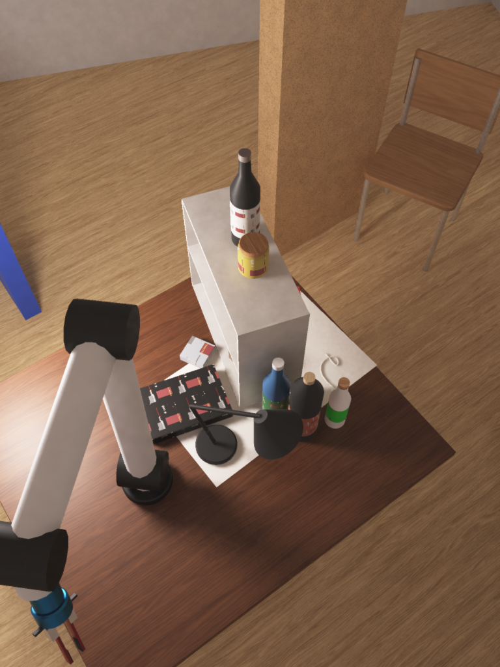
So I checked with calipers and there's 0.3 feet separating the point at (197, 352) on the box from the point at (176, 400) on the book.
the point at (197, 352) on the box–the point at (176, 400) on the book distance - 0.3 feet
